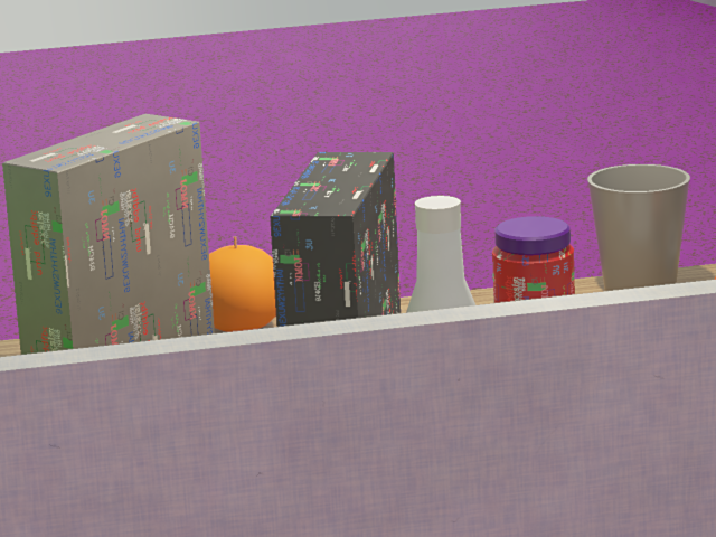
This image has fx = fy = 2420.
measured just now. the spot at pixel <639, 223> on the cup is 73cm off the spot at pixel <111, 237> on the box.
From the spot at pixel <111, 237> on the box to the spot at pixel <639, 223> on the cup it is 73cm.
